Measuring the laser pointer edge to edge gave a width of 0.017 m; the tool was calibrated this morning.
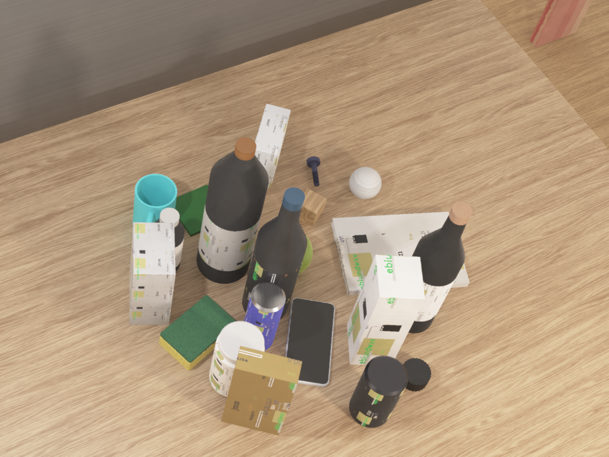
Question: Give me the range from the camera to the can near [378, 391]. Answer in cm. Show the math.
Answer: Physical span ≈ 6.4 cm
Endpoints: (358, 382), (397, 401)
Apparent span = √((397 − 358)² + (401 − 382)²) = 43 px
Focal length ≈ 1100 px
Depth = focal length × physical span ÷ apparent span = 1100 × 6.4 ÷ 43 = 163.7 cm
